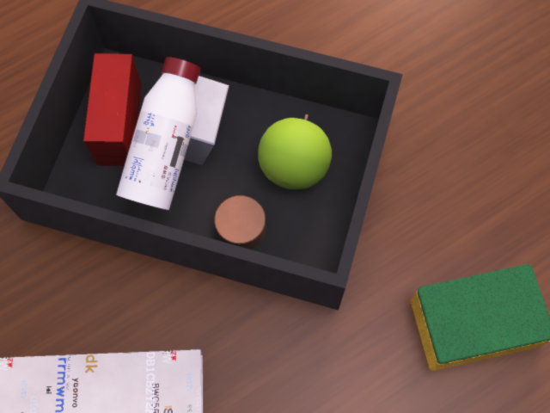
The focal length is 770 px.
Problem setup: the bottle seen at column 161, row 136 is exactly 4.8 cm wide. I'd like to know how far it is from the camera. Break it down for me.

Physical size: about 4.8 cm, as given
Opposite edges: (136, 124), (189, 139)
Size in the image = sqrt((189 - 136)^2 + (139 - 124)^2) = 55 px
Depth = focal length * physical size / size in the image = 770 * 4.8 / 55 = 67.2 cm
